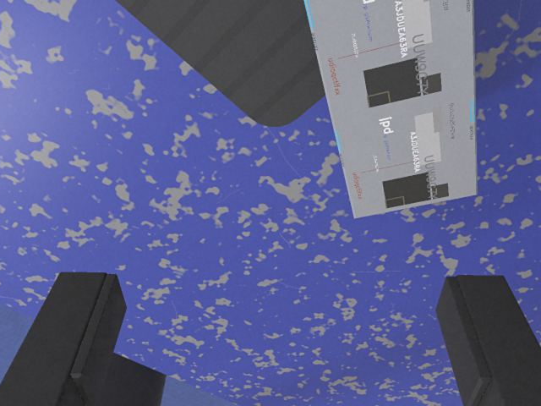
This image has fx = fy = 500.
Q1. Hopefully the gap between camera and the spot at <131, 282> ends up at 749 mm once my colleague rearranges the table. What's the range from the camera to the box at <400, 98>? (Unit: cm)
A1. 18 cm

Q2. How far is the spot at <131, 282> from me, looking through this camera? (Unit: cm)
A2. 34.4 cm

